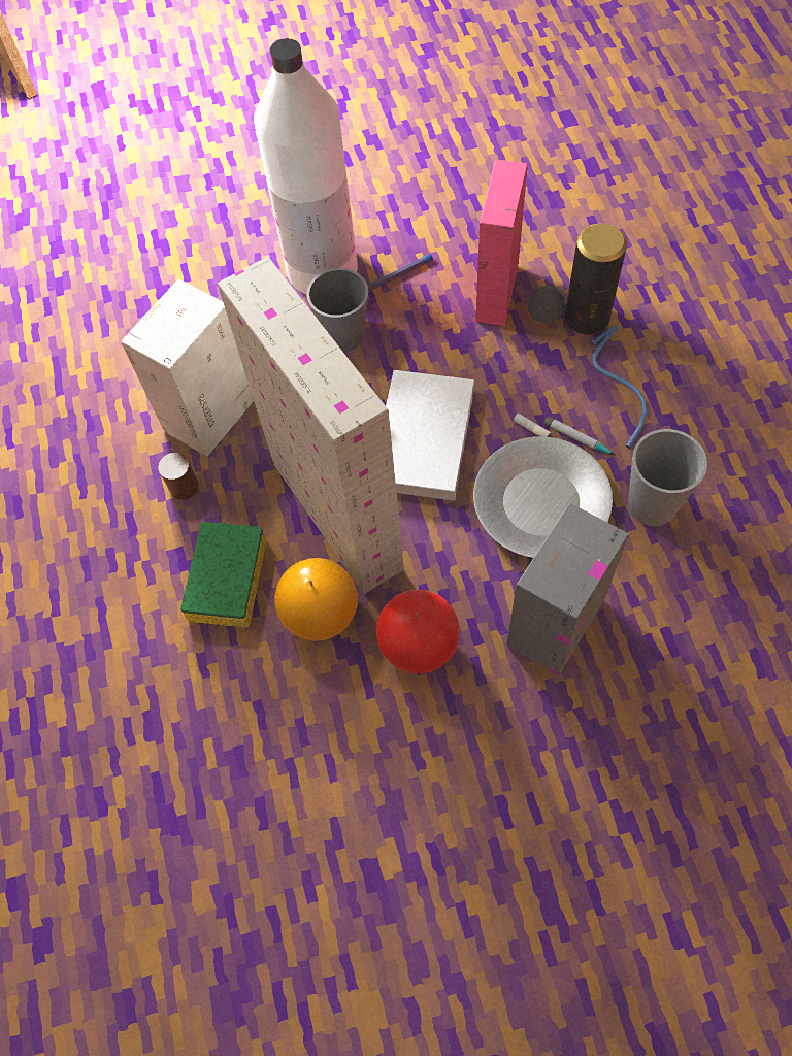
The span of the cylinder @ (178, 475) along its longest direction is 2.1 in.
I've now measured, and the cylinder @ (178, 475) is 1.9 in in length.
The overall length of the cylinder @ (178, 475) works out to 1.9 in.
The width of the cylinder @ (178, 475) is 1.2 in.
